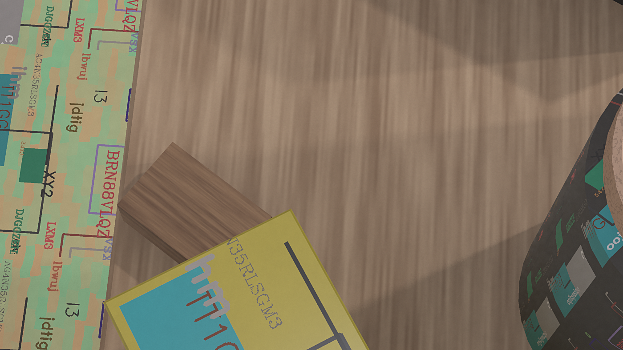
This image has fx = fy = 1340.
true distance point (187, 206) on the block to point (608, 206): 0.16 m
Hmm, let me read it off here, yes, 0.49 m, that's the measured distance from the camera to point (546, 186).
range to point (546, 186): 0.49 m
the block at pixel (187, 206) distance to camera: 0.47 m
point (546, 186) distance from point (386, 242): 0.06 m
